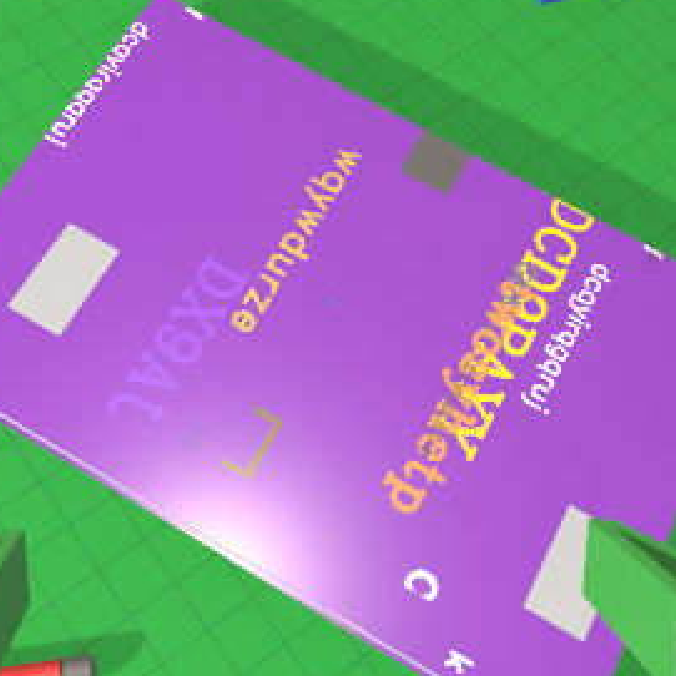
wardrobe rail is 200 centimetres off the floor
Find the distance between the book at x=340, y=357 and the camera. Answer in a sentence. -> It's roughly 23.8 centimetres from the lens.
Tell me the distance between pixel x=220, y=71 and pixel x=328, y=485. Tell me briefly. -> ~13.7 centimetres
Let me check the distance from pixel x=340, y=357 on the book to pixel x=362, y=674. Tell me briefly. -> Close to 8.8 centimetres.
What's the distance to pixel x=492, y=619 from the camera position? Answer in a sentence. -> The camera is 21.8 centimetres from pixel x=492, y=619.
